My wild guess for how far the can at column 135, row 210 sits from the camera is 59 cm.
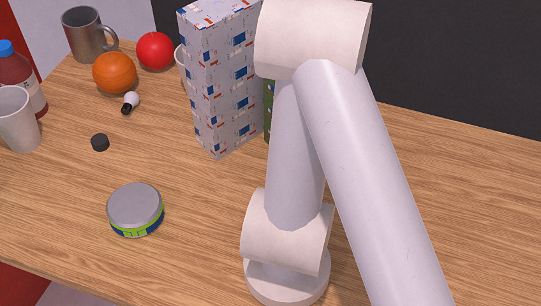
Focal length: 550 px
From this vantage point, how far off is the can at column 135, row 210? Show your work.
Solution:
Real size ≈ 8.2 cm
Edges: (108, 219), (162, 201)
Size in the image = √((162 − 108)² + (219 − 201)²) = 57 px
Distance from the camera = focal length × real size ÷ size in the image = 550 × 8.2 ÷ 57 = 79.1 cm
